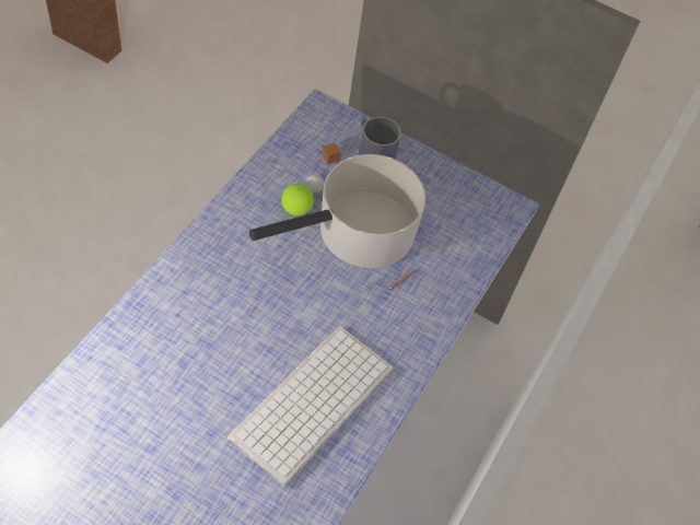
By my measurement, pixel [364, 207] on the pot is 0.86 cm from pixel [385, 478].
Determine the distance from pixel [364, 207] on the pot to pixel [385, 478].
0.86 cm can't be right. It looks like about 0.86 m.
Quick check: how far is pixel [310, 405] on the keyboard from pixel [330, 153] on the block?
0.58 m
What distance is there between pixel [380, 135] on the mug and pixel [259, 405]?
0.67 m
